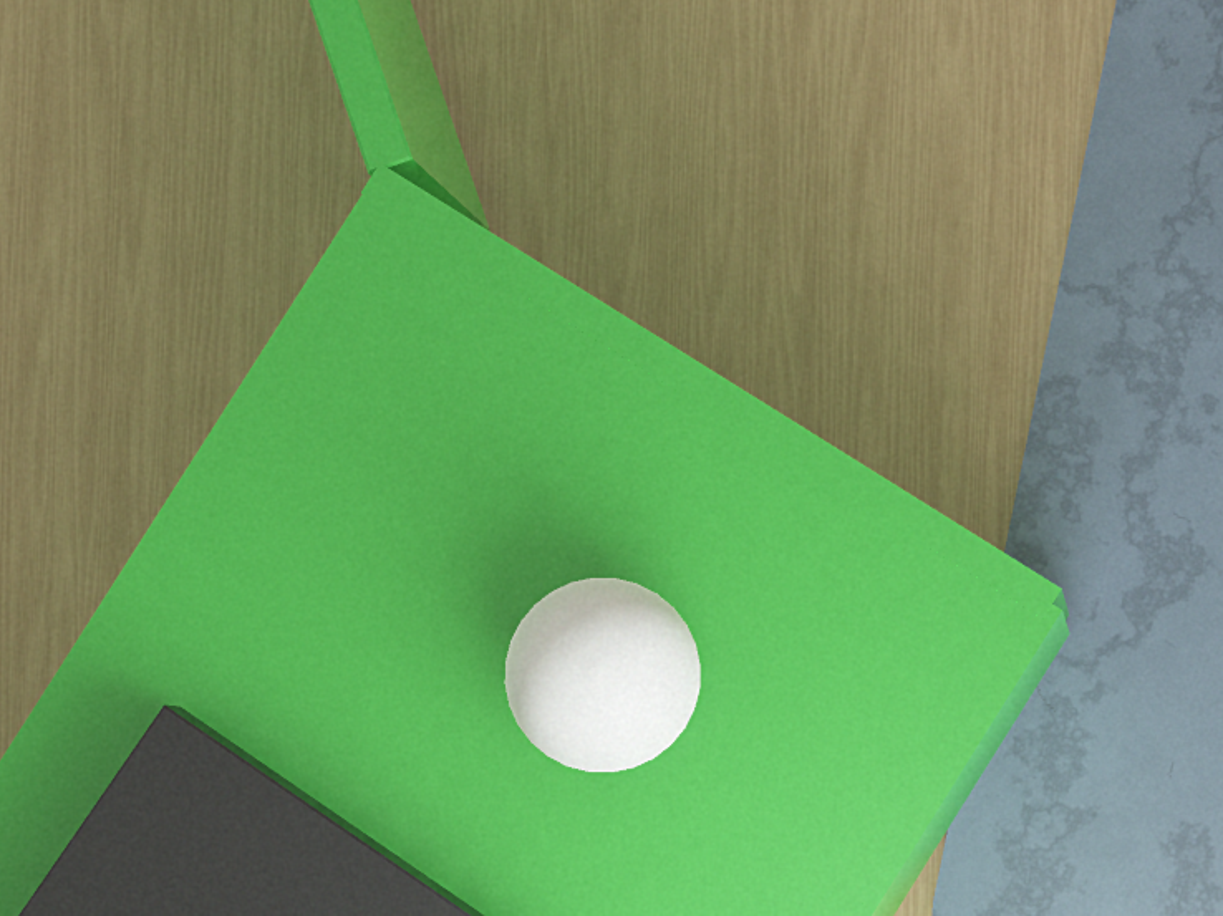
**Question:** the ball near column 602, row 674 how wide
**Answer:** Approx. 0.06 meters.

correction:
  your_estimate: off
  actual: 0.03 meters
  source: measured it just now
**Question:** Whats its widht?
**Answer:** 0.03 meters.

